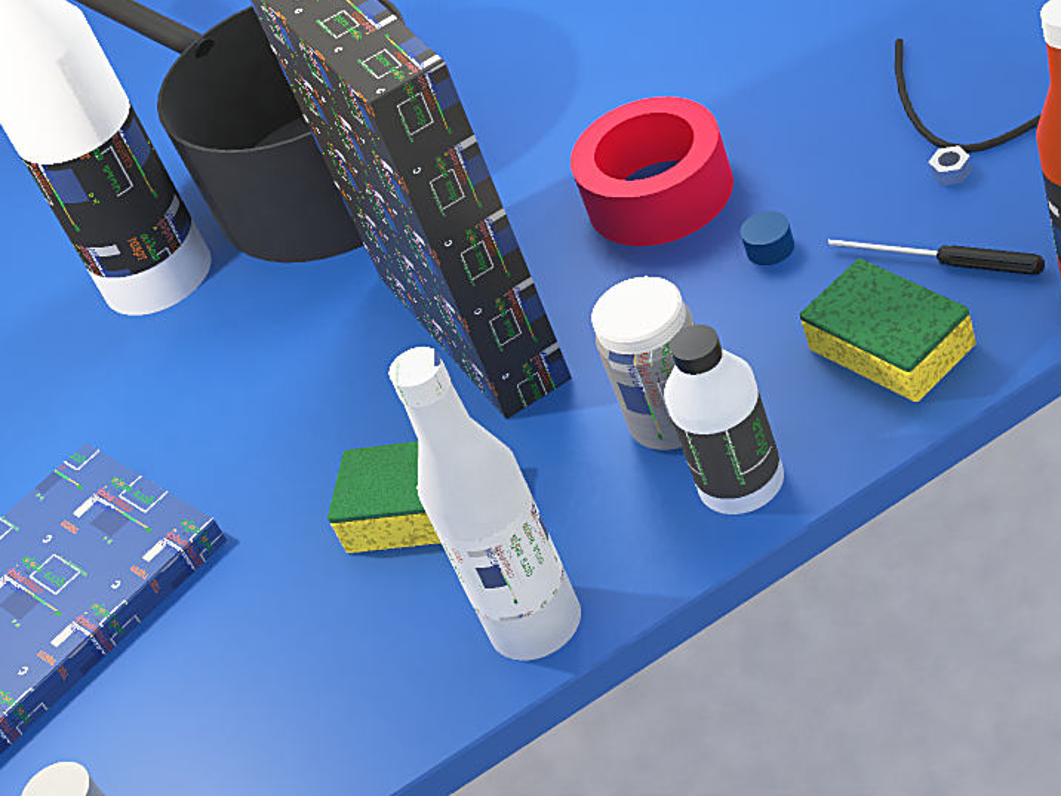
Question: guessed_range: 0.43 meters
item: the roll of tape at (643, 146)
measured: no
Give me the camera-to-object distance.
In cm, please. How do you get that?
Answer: Physical span ≈ 10.8 cm
Edges: (581, 195), (723, 148)
Span in pixels = √((723 − 581)² + (195 − 148)²) = 150 px
Focal length ≈ 2180 px
Depth = focal length × physical span ÷ span in pixels = 2180 × 10.8 ÷ 150 = 157.0 cm
